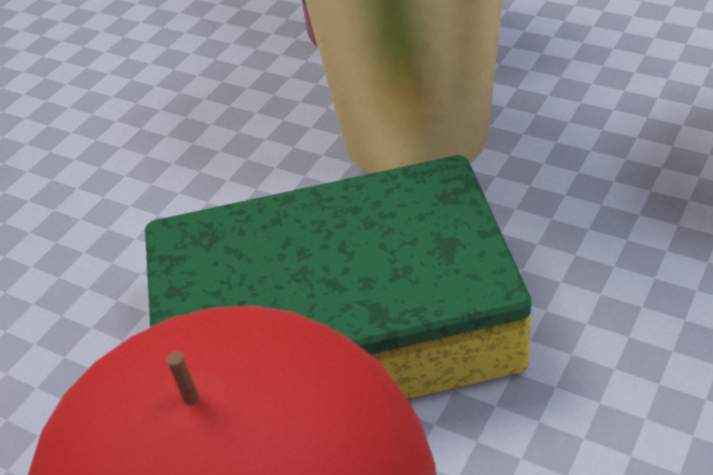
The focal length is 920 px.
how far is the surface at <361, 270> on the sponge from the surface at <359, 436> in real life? 75 millimeters
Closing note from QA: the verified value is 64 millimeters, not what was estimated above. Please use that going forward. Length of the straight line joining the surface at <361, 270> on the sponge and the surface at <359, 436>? 64 millimeters
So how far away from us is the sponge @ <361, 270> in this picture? 182 millimeters
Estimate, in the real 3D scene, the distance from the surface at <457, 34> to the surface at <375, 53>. 18 millimeters
